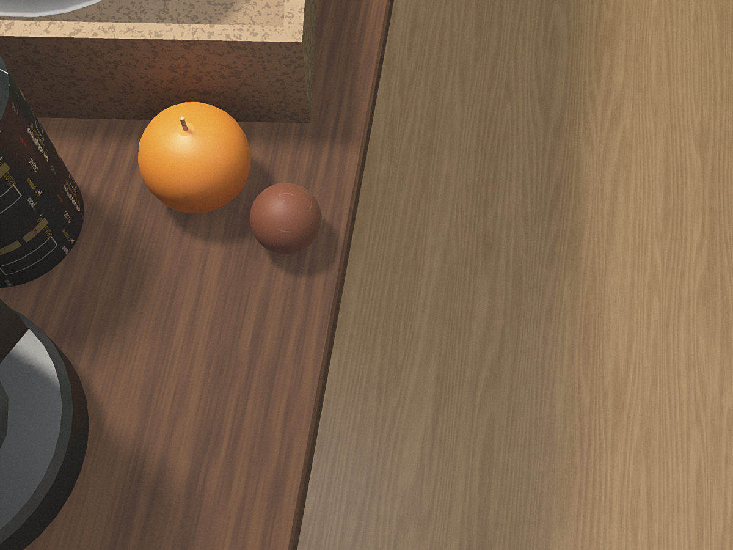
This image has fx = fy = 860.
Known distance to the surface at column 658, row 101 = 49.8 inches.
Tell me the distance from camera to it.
The depth is 49.8 inches.

